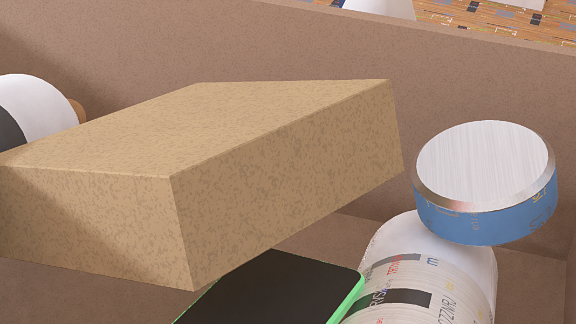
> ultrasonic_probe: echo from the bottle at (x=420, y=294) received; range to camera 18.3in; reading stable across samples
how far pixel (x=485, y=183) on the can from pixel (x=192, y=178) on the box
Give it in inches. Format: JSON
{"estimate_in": 7.3}
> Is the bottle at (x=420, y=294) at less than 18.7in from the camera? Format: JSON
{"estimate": true}
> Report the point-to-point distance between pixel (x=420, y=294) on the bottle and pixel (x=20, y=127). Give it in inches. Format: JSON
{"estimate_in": 9.6}
